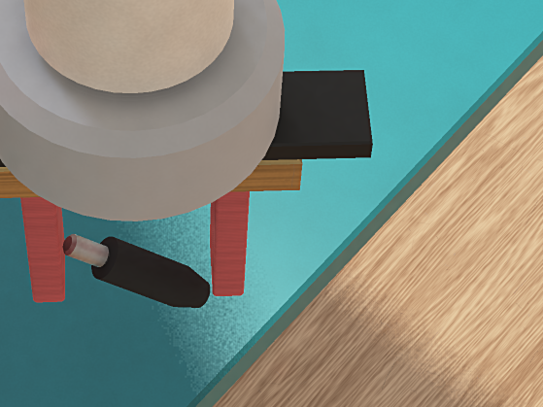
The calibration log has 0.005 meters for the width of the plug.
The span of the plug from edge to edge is 0.005 meters.
